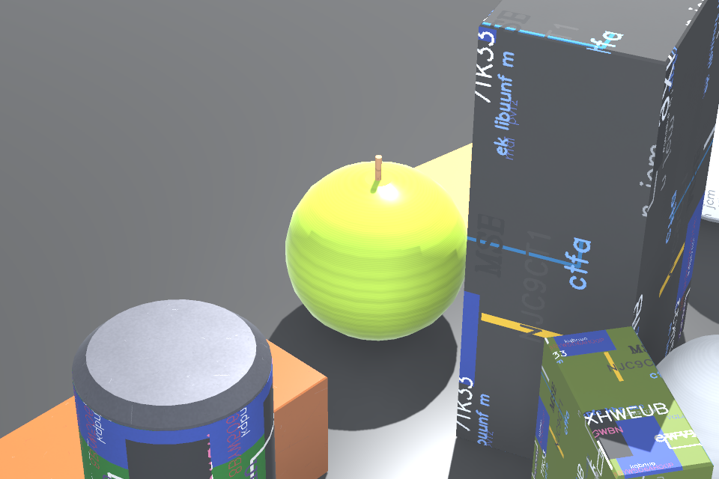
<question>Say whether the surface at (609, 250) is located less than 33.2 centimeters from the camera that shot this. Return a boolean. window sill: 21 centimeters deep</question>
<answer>false</answer>
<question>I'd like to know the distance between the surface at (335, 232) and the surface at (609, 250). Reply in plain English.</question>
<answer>I get 12.3 centimeters.</answer>
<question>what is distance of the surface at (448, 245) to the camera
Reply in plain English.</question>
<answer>It's 60.9 centimeters away.</answer>
